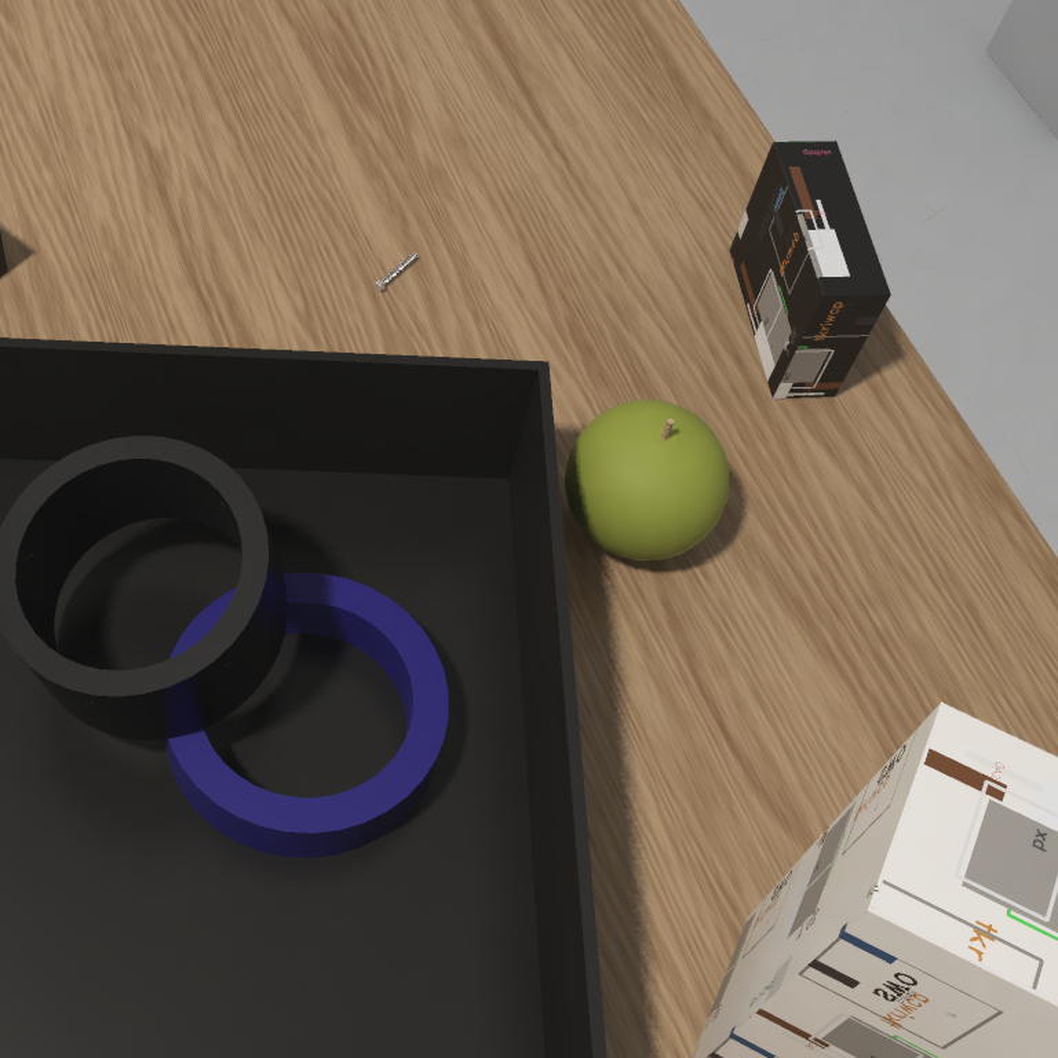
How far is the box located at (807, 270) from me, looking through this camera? Approx. 617 mm.
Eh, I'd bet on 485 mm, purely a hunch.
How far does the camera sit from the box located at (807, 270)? Approx. 617 mm.
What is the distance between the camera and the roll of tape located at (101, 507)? Approx. 547 mm.
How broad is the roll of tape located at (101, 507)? Approx. 92 mm.
